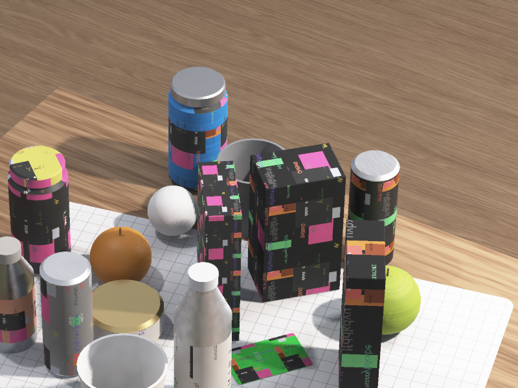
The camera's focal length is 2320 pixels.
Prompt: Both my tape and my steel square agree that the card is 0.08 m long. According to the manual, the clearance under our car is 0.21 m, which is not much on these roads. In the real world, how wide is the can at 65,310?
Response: 0.05 m wide.

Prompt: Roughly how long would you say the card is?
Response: 0.08 m.

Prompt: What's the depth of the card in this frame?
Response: Depth: 2.39 m.

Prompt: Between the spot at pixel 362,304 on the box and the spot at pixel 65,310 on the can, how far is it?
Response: It comes to 0.3 m.

